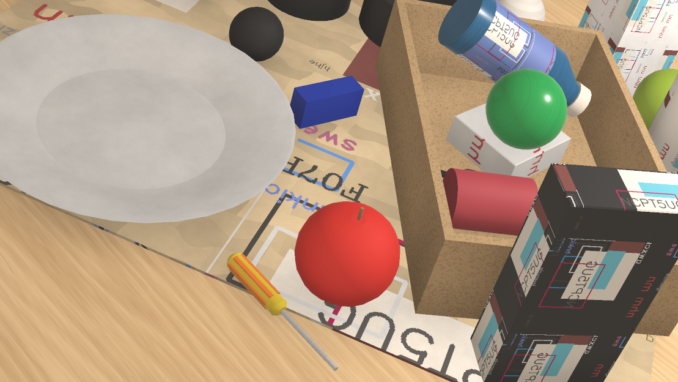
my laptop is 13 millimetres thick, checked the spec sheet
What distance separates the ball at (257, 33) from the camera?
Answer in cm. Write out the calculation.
Real size ≈ 4.7 cm
Edge pixels: (235, 17), (280, 47)
Size in pixels = √((280 − 235)² + (47 − 17)²) = 54 px
Focal length ≈ 1030 px
Depth = focal length × real size / size in pixels = 1030 × 4.7 / 54 = 89.6 cm
